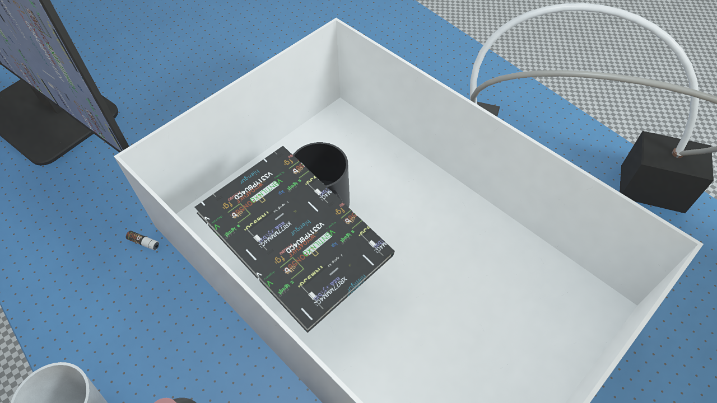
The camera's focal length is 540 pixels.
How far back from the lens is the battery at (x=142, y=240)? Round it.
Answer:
81 cm.
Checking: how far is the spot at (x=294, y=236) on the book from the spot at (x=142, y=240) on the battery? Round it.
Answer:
27 cm.
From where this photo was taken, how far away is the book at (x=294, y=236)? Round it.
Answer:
69 cm.
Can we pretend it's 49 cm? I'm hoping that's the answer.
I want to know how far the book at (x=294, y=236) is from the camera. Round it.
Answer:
69 cm.
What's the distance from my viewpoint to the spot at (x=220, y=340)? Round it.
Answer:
73 cm.
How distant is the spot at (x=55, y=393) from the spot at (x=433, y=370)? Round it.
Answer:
46 cm.
